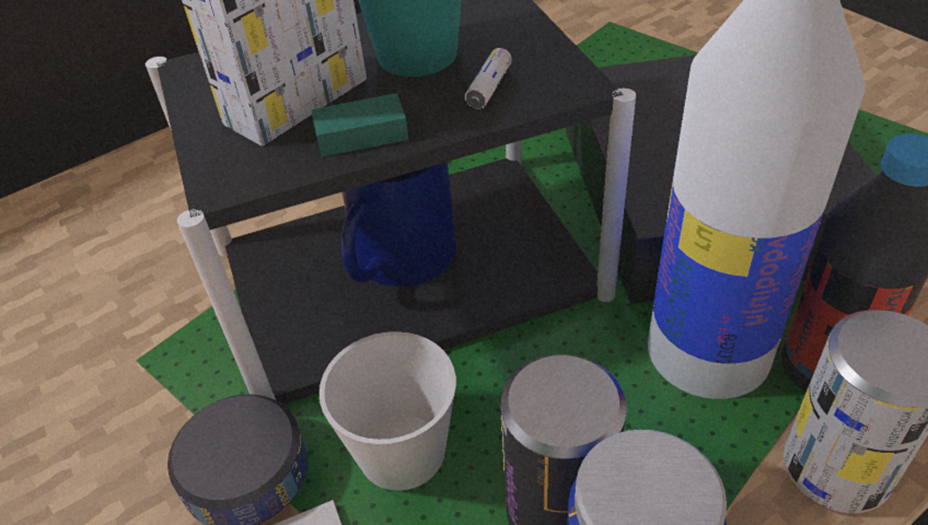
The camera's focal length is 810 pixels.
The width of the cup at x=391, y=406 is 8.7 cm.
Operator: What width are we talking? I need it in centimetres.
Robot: 8.7 cm
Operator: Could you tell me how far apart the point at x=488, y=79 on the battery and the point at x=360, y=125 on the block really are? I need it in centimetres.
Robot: 9.5 cm
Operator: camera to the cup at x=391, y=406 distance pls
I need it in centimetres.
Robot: 60.5 cm
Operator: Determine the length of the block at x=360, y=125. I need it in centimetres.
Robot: 5.6 cm
